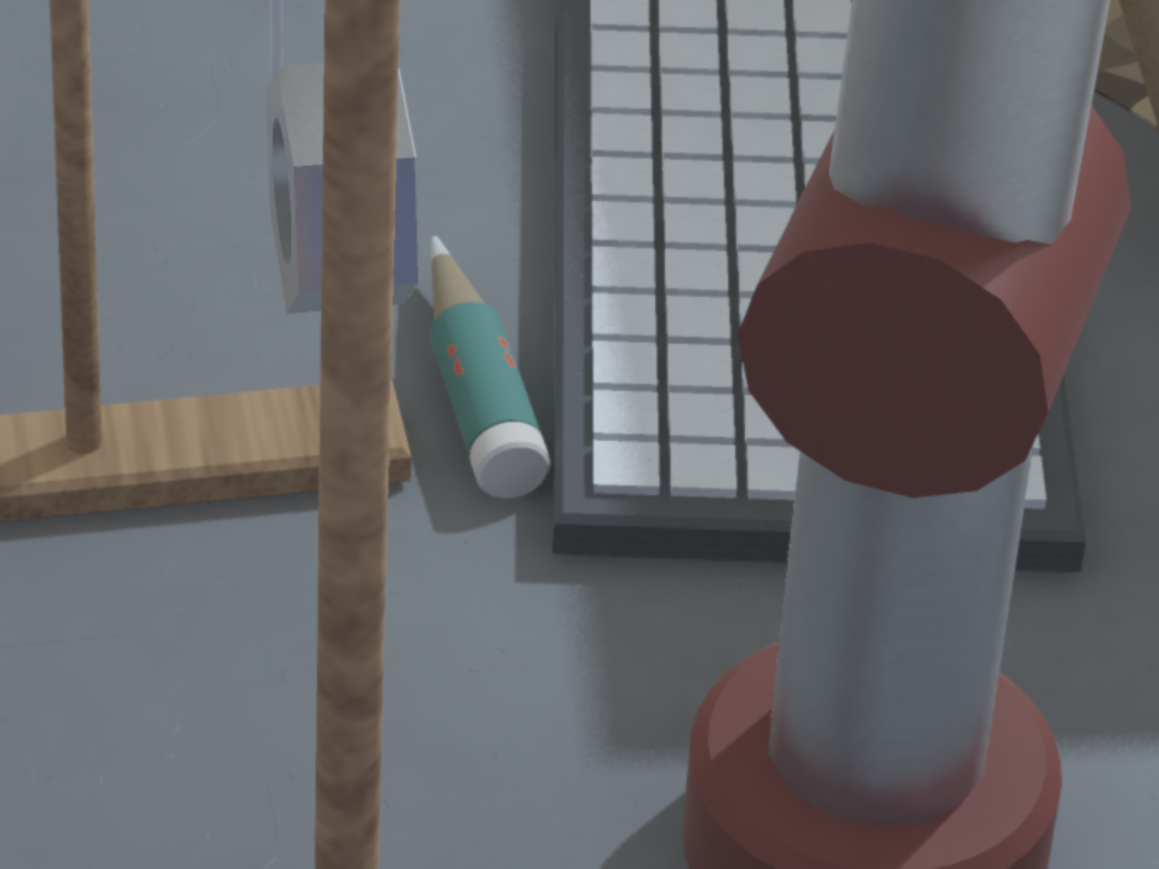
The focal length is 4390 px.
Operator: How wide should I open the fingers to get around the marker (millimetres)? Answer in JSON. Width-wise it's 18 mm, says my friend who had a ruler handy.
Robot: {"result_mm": 18}
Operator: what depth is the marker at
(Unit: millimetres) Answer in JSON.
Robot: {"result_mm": 1078}
